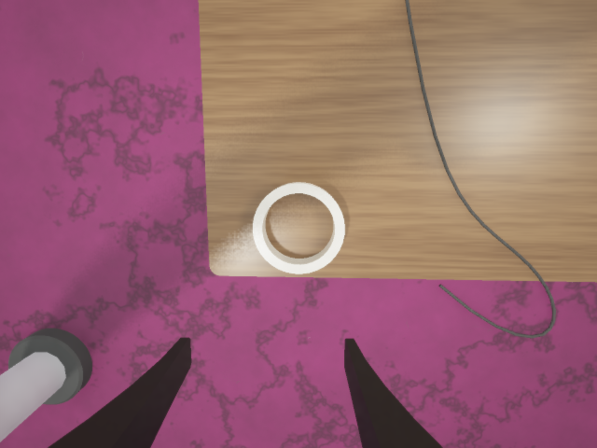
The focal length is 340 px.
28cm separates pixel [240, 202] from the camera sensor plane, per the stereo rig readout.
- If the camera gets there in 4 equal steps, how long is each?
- 7cm.
